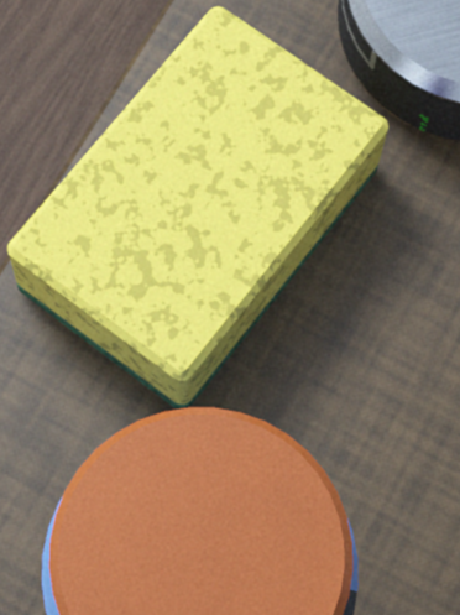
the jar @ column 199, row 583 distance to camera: 37.4 centimetres
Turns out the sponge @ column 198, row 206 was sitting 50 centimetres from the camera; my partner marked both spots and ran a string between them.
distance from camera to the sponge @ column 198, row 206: 50 centimetres
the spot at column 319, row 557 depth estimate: 38 centimetres
